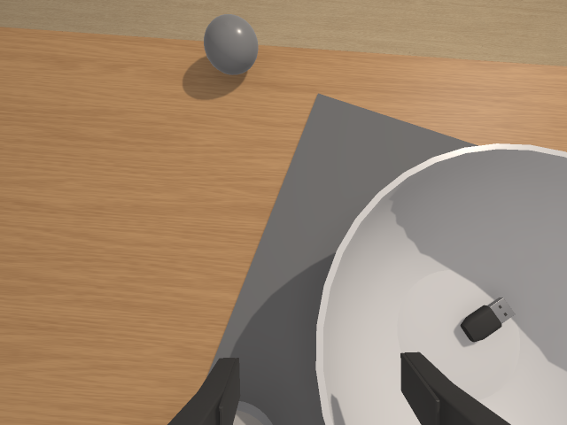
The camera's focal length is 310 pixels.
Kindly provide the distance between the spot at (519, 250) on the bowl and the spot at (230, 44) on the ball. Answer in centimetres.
23.6

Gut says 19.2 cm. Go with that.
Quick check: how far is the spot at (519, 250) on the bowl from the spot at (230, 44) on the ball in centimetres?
23.6

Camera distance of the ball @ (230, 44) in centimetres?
21.5

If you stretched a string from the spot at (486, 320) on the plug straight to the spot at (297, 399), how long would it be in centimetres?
12.8

